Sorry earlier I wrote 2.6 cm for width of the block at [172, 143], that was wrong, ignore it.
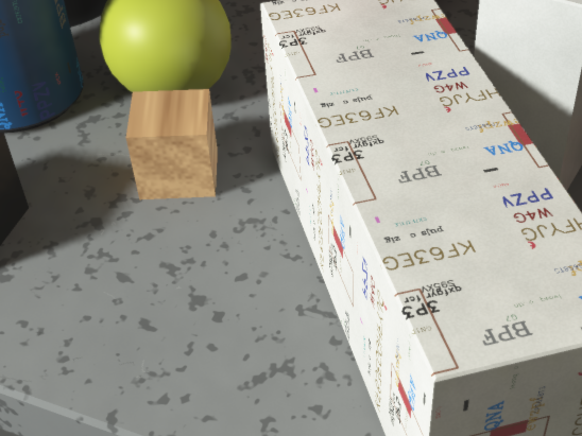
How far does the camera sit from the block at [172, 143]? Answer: Approximately 39.6 cm
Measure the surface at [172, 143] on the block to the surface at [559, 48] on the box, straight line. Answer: Approximately 16 cm
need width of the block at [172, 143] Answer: Approximately 3.6 cm
